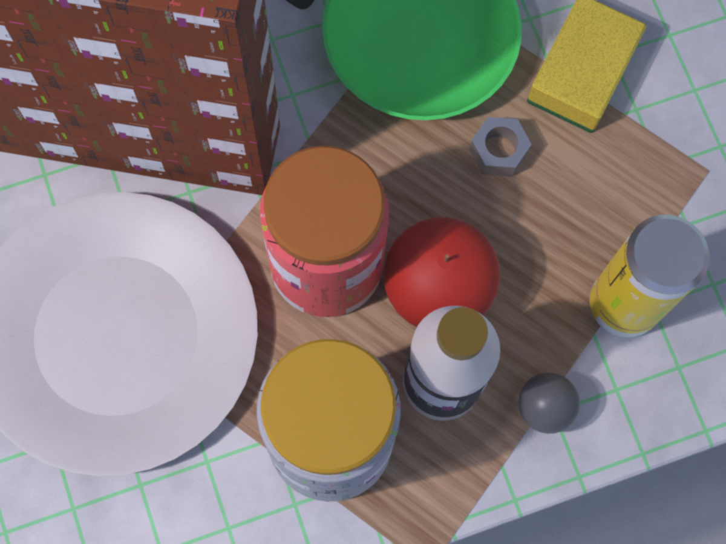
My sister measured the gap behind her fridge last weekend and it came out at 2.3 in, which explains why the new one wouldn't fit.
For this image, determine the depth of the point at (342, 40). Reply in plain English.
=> The camera sees the point at (342, 40) at a depth of 38.5 in.
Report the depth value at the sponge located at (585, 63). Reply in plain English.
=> The scene depth at the sponge located at (585, 63) is 37.7 in.
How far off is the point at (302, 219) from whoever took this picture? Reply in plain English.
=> The camera is separated from the point at (302, 219) by 31.6 in.
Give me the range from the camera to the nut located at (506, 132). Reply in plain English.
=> The distance between the lens and the nut located at (506, 132) is 38 in.
